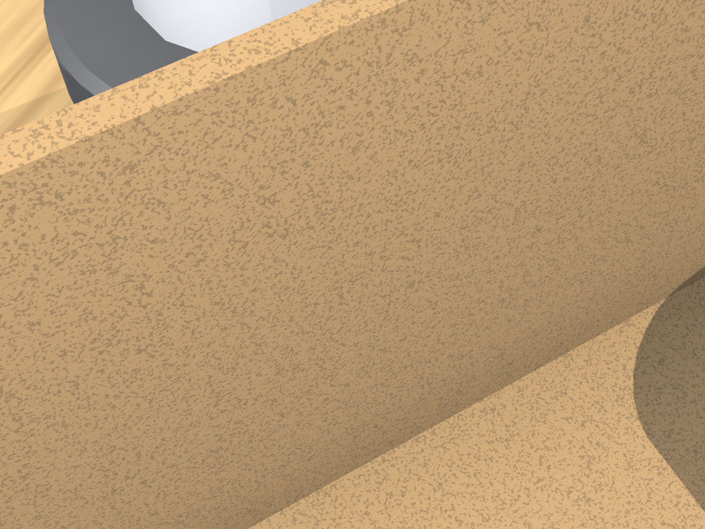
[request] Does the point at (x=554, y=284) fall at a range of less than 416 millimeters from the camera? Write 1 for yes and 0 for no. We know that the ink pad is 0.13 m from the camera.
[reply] 1
